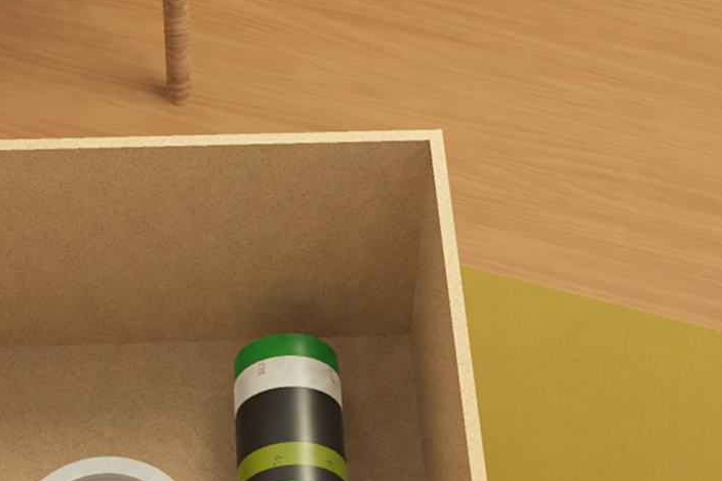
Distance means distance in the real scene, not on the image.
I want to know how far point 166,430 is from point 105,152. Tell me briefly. The distance from point 166,430 to point 105,152 is 17.6 cm.
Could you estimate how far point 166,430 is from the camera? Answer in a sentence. Relative to the camera, point 166,430 sits at a depth of 107.5 cm.
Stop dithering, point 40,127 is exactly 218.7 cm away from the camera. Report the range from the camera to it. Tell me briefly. Point 40,127 has a depth from the camera of 218.7 cm.
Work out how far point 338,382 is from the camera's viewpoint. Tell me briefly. The distance from the camera to point 338,382 is 105.5 cm.
